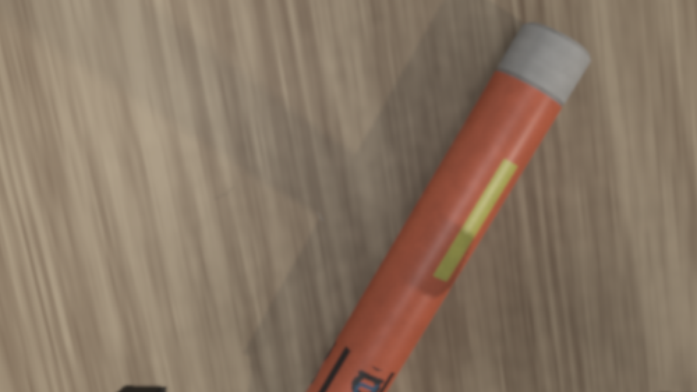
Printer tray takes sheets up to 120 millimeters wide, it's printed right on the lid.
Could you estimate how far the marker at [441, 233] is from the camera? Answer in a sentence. Along the camera's viewing axis, the marker at [441, 233] is 149 millimeters out.
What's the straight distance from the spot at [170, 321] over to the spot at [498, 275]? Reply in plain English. Straight-line distance, the spot at [170, 321] to the spot at [498, 275]: 90 millimeters.
